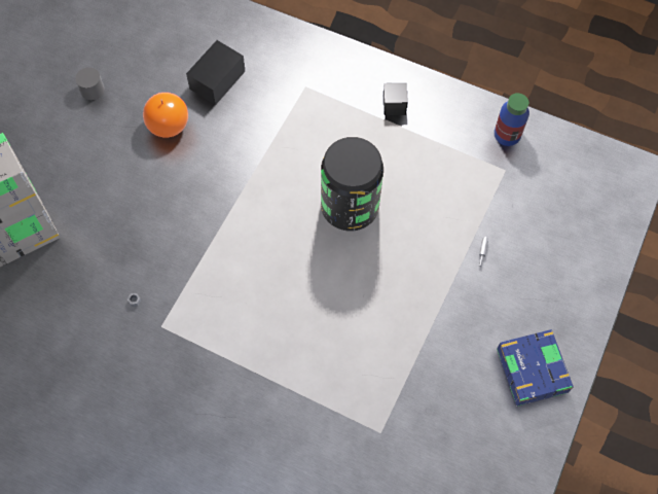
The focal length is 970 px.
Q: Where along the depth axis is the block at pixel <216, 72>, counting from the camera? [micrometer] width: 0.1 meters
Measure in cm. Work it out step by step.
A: Physical size ≈ 10.0 cm (given)
Endpoints: (197, 93), (234, 50)
Size in pixels = sqrt((234 - 197)^2 + (93 - 50)^2) = 57 px
Depth = focal length * physical size / size in pixels = 970 * 10.0 / 57 = 170.2 cm
